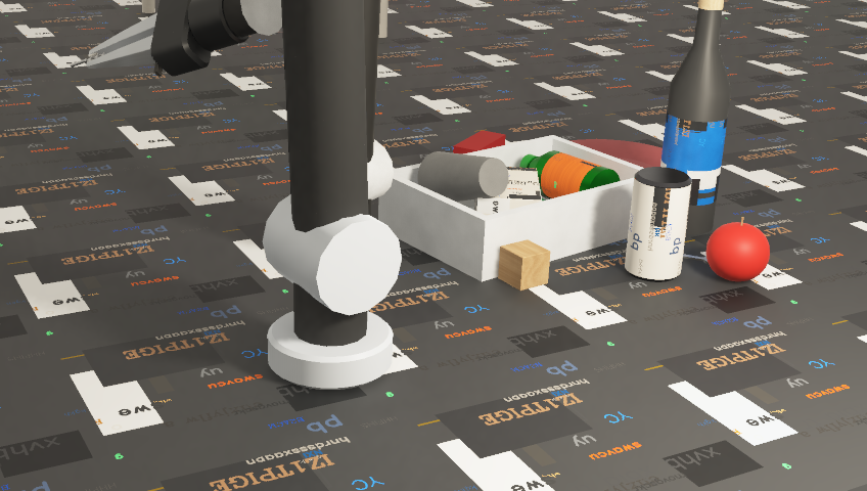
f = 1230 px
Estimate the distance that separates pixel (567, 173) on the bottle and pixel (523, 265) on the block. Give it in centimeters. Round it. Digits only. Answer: 22
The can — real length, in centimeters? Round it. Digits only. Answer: 13
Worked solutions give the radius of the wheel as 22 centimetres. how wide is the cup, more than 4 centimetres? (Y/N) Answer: Y
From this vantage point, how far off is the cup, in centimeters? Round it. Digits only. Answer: 146
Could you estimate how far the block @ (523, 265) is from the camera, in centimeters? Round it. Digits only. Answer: 138
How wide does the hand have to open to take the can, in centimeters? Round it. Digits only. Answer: 6
